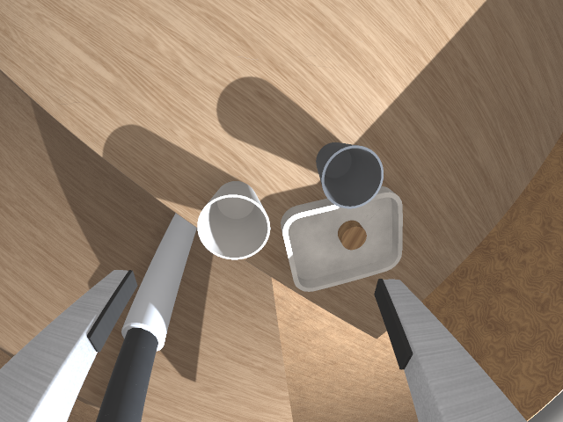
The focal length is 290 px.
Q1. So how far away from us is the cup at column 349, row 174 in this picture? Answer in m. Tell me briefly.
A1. Maybe 0.39 m.

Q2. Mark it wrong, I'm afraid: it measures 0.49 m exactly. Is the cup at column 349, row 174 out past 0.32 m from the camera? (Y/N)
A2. Y

